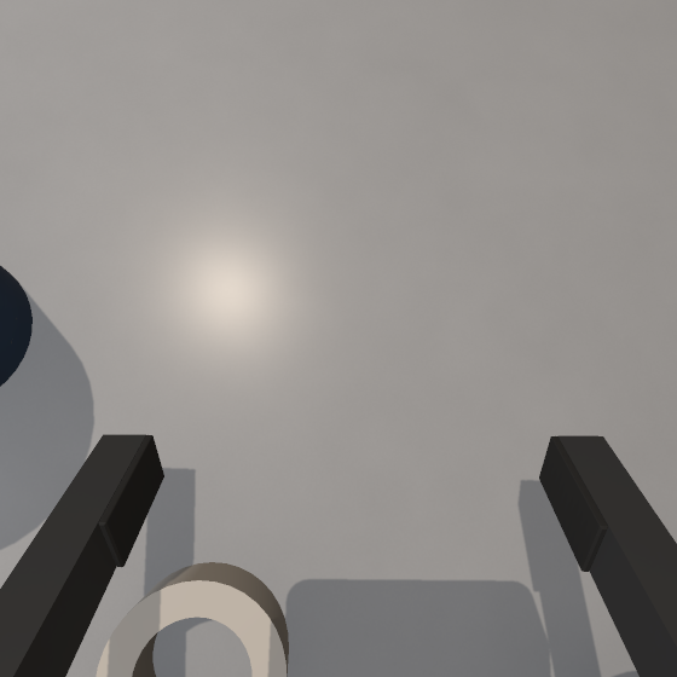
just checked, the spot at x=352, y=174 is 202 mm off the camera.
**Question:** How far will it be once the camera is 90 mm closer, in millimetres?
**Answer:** 112 mm

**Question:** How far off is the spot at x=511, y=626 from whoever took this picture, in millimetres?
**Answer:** Around 170 mm

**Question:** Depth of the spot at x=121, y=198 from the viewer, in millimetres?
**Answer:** Around 192 mm

